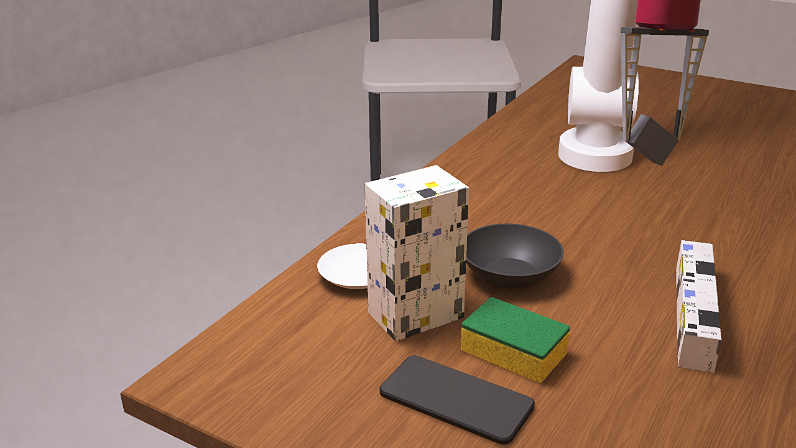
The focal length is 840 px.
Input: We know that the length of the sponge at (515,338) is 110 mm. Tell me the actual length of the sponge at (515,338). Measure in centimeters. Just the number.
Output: 11
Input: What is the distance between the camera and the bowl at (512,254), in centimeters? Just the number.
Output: 108.9
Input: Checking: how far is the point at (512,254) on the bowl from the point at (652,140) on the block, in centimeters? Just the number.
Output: 31.7
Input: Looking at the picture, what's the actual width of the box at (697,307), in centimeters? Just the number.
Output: 4.3
